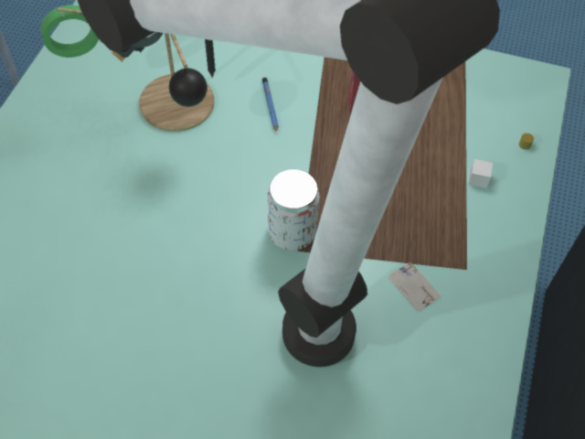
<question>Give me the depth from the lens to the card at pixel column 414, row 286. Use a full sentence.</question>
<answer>The z-distance from the camera to the card at pixel column 414, row 286 is 55in.</answer>
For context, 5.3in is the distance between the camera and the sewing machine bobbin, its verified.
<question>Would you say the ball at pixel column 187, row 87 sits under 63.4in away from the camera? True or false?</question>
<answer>True</answer>
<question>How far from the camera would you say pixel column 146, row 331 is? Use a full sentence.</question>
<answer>Pixel column 146, row 331 sits 52.8in from the camera.</answer>
